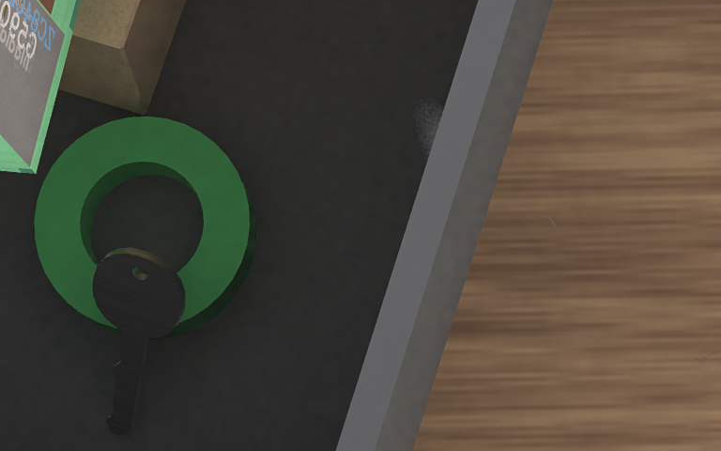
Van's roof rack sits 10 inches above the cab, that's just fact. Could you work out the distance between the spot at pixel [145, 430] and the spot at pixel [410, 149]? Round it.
4 inches
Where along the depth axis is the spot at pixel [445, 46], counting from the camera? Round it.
32 inches
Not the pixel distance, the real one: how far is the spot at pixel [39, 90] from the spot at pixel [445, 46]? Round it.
6 inches
